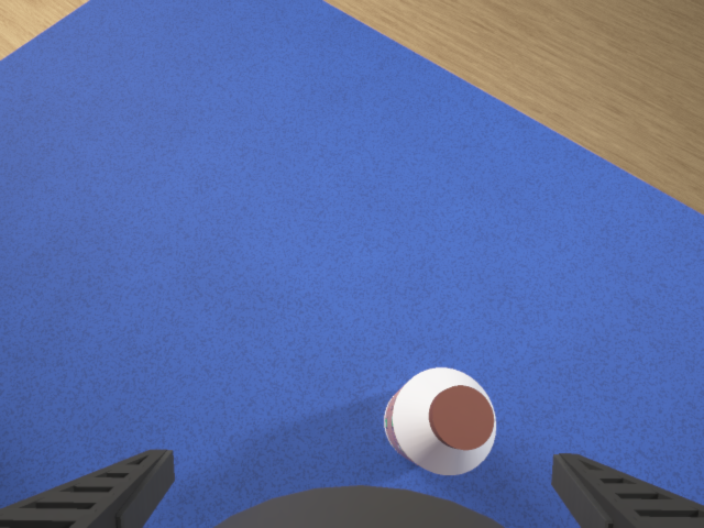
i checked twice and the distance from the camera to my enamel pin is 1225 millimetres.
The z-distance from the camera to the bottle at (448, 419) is 204 millimetres.
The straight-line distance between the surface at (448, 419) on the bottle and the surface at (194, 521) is 236 millimetres.
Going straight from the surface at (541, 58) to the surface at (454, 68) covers 318 millimetres.
